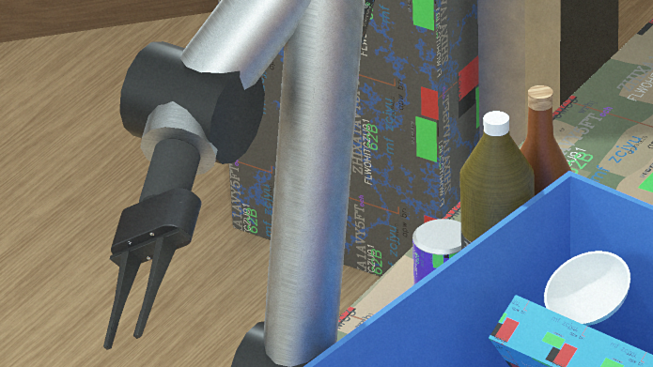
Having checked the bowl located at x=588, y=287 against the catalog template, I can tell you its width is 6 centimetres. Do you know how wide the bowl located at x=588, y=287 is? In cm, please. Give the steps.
Real size = 6.0 cm (as stated)
No estimate is needed, so the answer is 6.0 cm.
